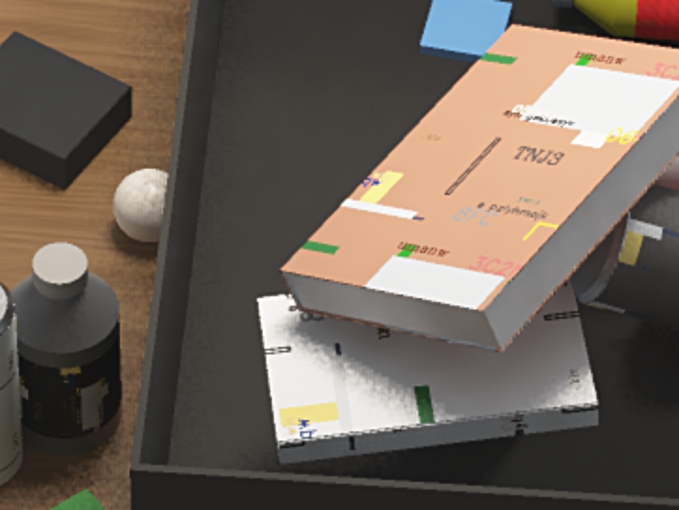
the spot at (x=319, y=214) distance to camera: 9.7 feet
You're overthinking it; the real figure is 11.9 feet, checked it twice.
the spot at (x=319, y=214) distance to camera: 11.9 feet
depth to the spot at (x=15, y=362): 11.1 feet
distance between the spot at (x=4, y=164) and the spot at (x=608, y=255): 1.7 feet
